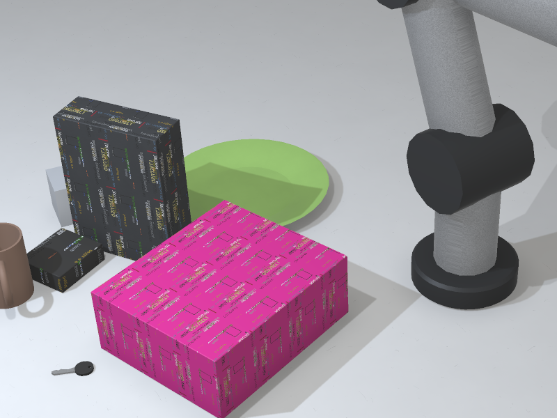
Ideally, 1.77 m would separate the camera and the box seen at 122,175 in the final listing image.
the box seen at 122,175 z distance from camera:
1.52 m
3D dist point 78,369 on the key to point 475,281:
0.51 m
